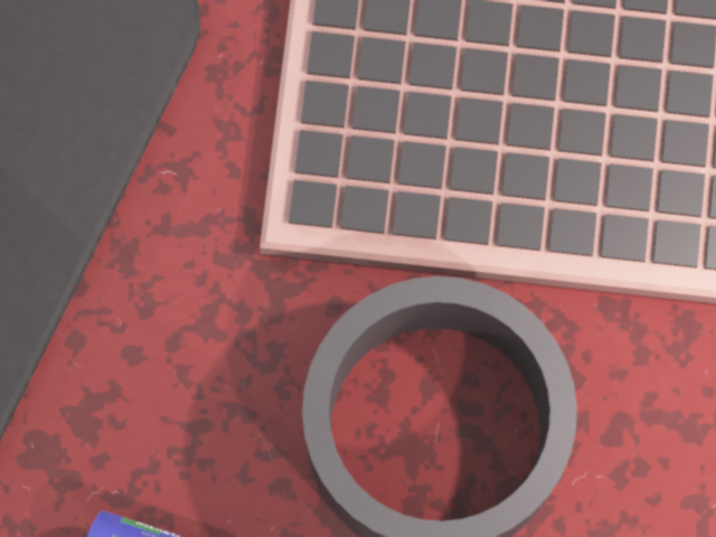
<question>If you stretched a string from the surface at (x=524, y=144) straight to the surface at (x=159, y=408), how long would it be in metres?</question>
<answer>0.164 m</answer>
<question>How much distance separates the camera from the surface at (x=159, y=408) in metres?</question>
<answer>0.859 m</answer>
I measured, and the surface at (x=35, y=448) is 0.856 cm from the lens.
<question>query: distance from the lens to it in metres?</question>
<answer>Roughly 0.856 m. The 0.856 cm figure must have the wrong number or unit.</answer>
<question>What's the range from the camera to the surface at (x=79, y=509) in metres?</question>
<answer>0.851 m</answer>
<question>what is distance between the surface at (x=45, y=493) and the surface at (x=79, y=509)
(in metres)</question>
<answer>0.014 m</answer>
